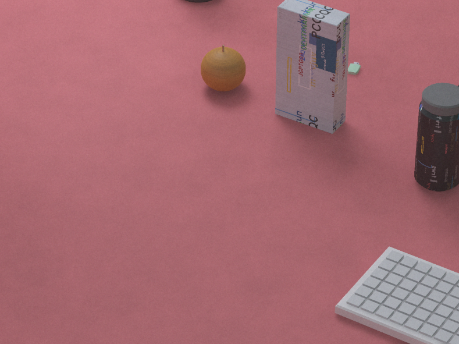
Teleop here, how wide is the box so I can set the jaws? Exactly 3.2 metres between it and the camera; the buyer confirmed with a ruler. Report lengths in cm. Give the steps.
Distance ~ 320.0 cm, as given
Edges: (276, 62), (347, 65)
Apparent size = sqrt((347 - 276)**2 + (65 - 62)**2) = 71 px
Focal length ~ 1860 px
True size = distance * apparent size / focal length = 320.0 * 71 / 1860 = 12.2 cm
